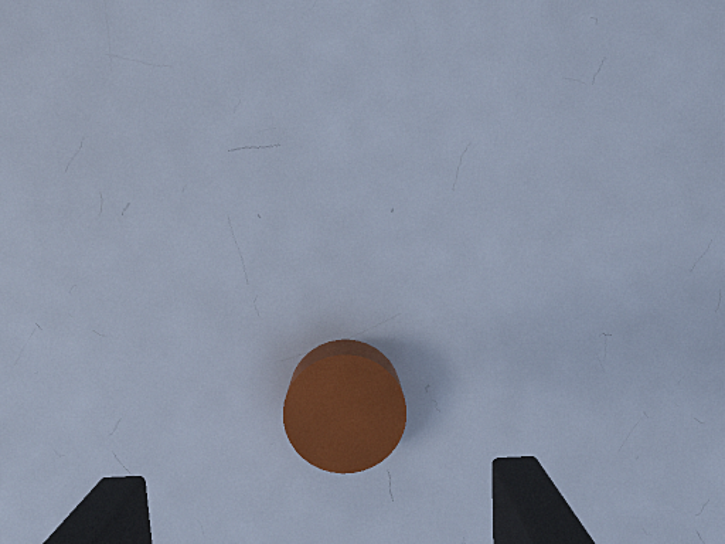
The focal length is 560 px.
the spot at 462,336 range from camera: 0.229m
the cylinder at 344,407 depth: 0.208m
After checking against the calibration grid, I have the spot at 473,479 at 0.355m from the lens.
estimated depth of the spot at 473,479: 0.355m
